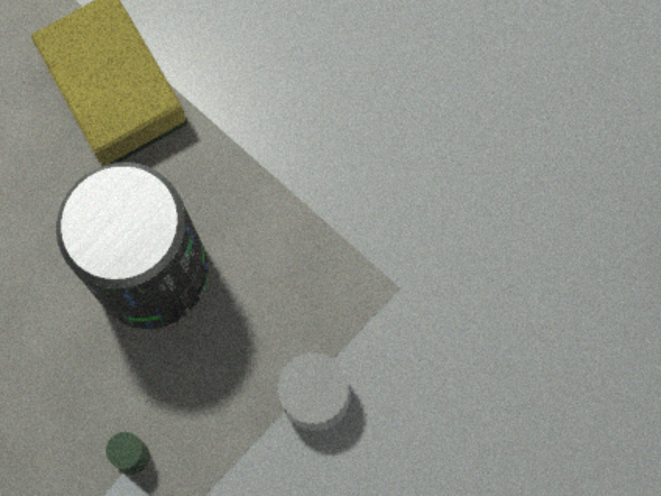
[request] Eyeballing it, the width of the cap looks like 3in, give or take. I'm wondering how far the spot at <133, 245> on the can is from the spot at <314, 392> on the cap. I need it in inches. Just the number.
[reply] 5.6
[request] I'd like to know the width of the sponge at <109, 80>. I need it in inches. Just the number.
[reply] 2.5
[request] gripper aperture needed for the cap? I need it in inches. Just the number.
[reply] 1.6
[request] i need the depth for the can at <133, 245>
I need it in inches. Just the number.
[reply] 30.1
